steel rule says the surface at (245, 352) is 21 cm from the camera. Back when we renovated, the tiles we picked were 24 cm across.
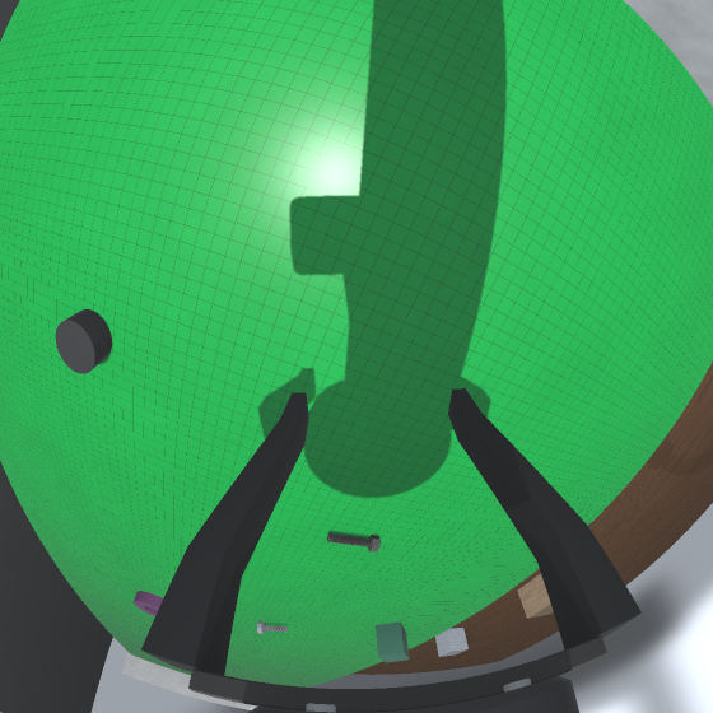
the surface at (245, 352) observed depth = 21 cm
